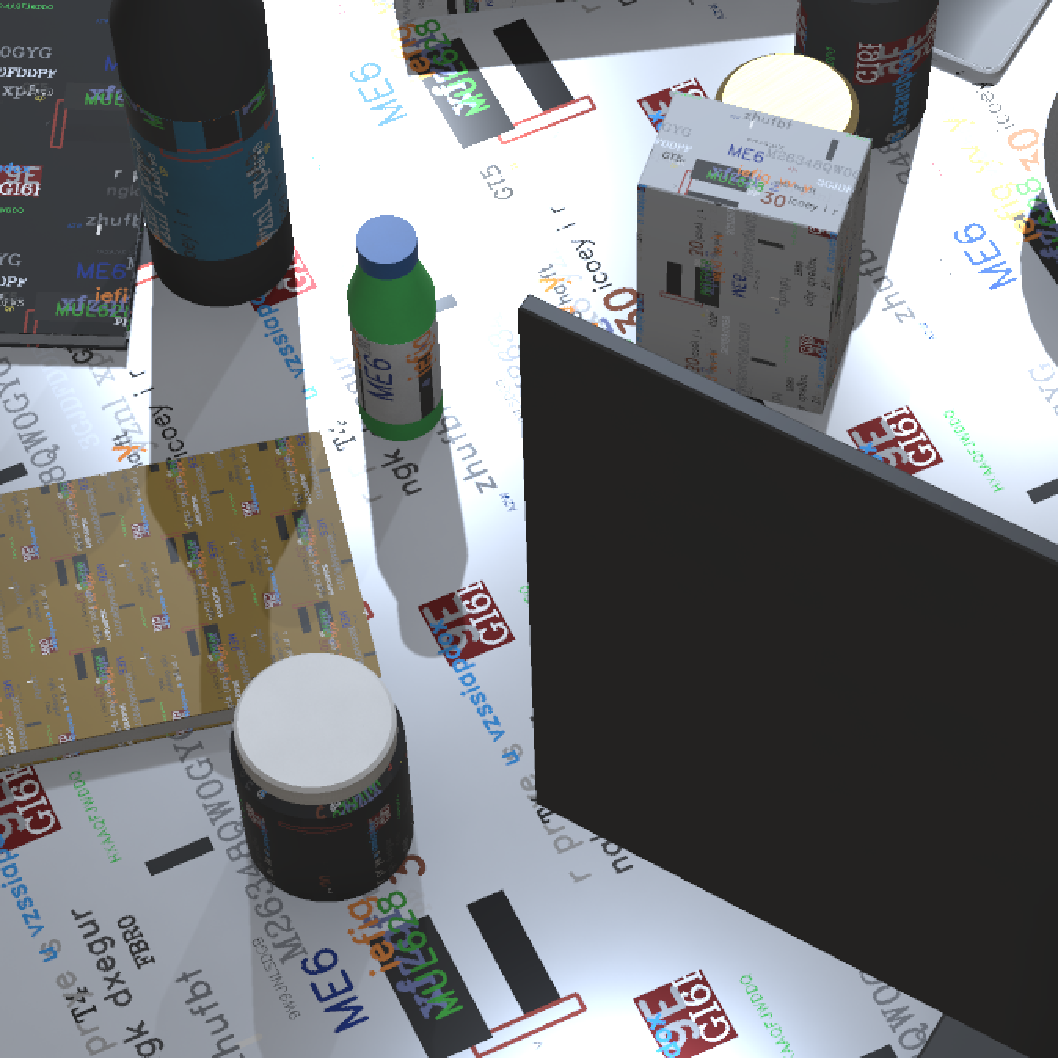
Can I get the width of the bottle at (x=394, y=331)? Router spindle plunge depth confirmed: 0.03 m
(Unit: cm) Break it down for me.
Depth ≈ 179.3 cm
Endpoints: (350, 331), (437, 324)
Span in pixels = √((437 - 350)² + (331 - 324)²) = 87 px
Focal length ≈ 3600 px
True span = depth · span in pixels / focal length = 179.3 · 87 / 3600 = 4.3 cm
